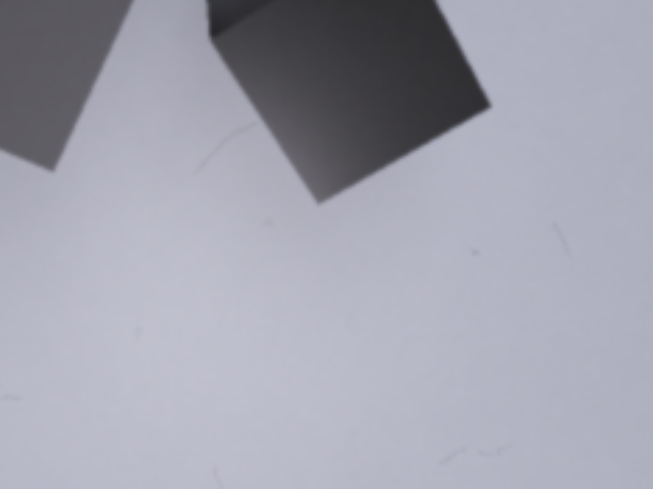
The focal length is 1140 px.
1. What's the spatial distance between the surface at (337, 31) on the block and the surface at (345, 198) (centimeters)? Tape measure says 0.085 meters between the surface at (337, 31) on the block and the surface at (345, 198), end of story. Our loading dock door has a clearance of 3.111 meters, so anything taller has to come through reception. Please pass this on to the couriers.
8.5
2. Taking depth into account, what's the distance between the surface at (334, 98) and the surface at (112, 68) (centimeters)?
7.2
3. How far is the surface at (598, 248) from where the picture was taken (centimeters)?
30.7
